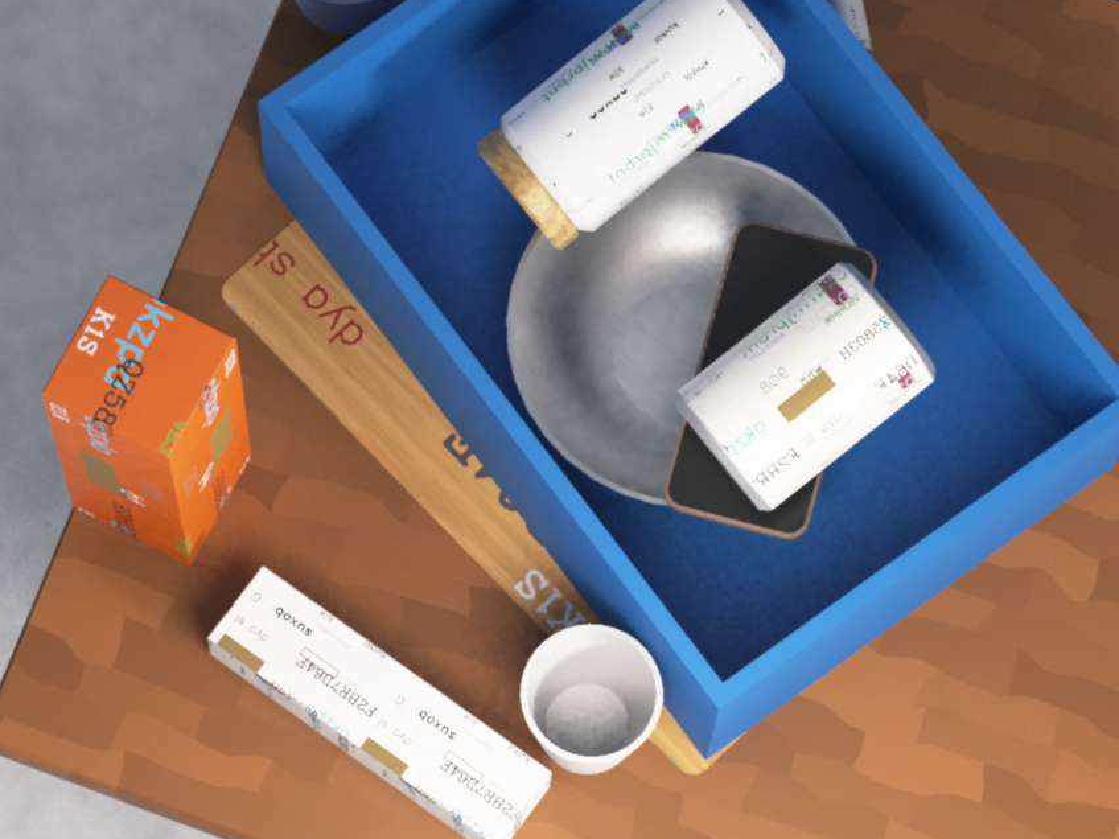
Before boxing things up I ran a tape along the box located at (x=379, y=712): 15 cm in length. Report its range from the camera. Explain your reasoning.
Real span ≈ 15.0 cm (from the question)
Edges: (233, 607), (525, 817)
Span in pixels = √((525 − 233)² + (817 − 607)²) = 360 px
Focal length ≈ 4930 px
Depth = focal length × real span / span in pixels = 4930 × 15.0 / 360 = 205.4 cm
